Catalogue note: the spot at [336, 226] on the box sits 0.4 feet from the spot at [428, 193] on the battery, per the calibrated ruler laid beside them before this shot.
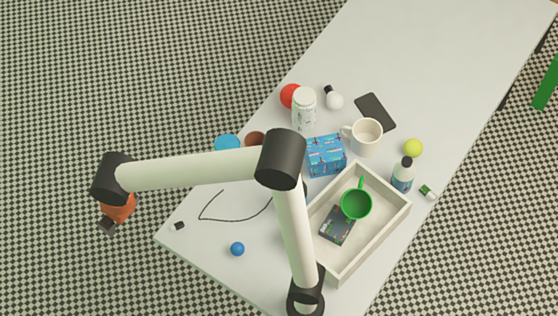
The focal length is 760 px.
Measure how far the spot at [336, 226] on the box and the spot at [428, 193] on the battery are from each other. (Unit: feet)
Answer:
0.4
